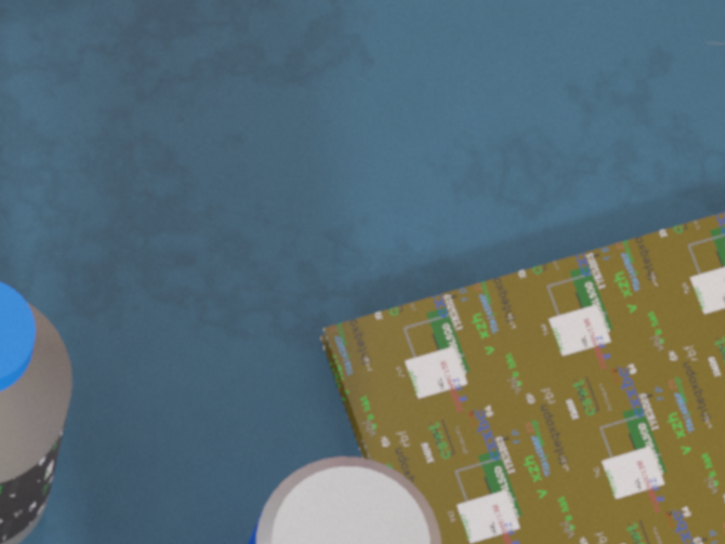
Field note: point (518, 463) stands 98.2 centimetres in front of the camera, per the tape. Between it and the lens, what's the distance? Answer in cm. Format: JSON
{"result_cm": 98.2}
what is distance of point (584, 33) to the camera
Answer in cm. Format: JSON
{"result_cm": 103.7}
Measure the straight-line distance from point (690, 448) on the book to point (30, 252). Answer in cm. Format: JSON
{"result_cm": 19.4}
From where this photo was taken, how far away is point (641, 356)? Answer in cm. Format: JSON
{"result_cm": 99.8}
